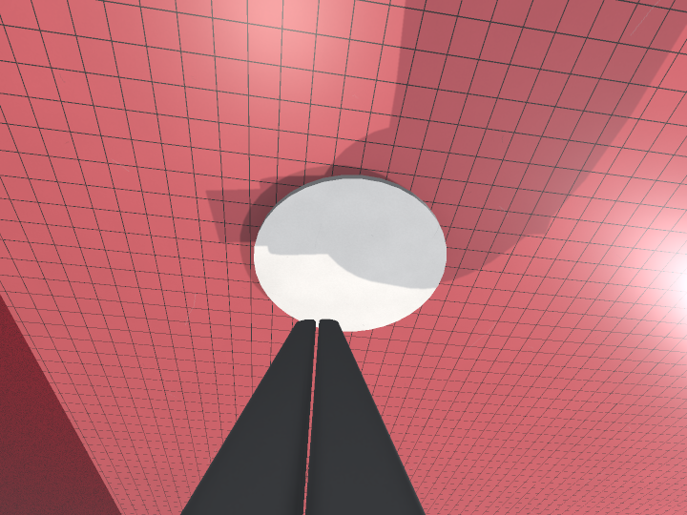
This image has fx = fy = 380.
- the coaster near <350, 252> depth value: 19 centimeters
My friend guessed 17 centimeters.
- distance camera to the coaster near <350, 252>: 19 centimeters
